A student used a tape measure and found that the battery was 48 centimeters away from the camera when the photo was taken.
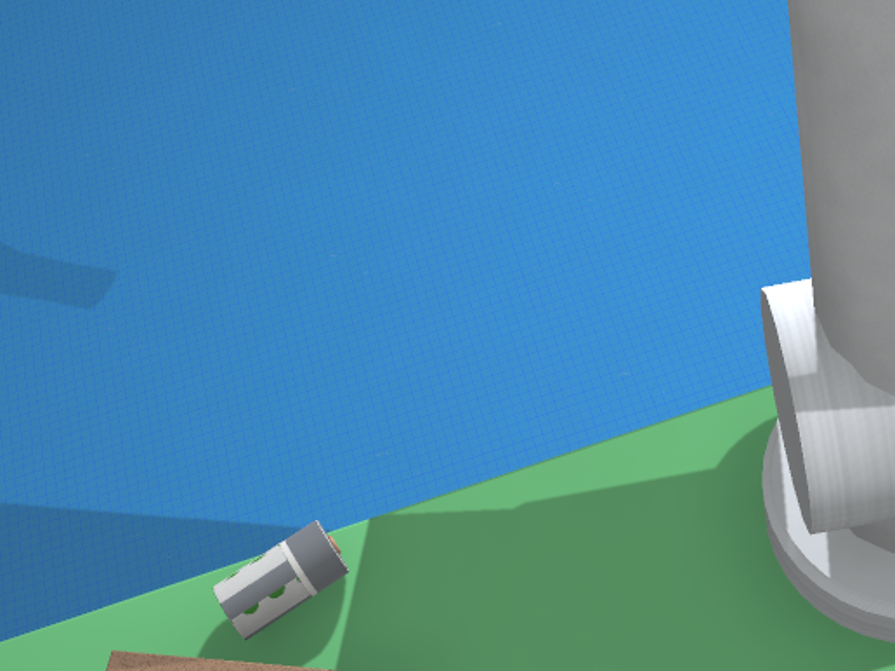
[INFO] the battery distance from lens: 48 centimeters
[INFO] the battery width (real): 2 centimeters
